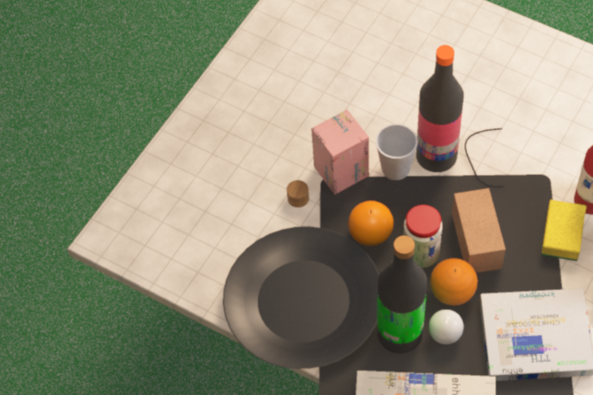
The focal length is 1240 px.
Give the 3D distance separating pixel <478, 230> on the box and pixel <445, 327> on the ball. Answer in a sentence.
As the crow flies, pixel <478, 230> on the box to pixel <445, 327> on the ball is 0.6 ft.
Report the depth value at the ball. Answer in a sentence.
The scene depth at the ball is 6.6 ft.
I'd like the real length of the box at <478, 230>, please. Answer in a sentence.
The longest visible dimension of the box at <478, 230> is 0.5 ft.
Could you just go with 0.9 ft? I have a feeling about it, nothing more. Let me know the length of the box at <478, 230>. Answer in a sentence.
The true length of the box at <478, 230>, not its pixel size, is 0.5 ft.
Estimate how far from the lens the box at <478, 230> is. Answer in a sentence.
Measured from the camera, the box at <478, 230> is 6.9 ft away.
